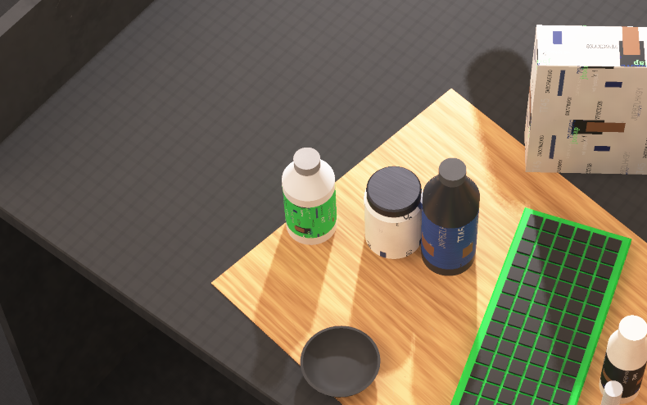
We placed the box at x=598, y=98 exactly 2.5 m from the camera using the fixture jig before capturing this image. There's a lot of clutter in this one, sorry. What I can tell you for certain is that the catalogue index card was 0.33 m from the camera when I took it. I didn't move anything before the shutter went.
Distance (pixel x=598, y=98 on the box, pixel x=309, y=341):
0.55 m.
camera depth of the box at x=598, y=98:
2.5 m.
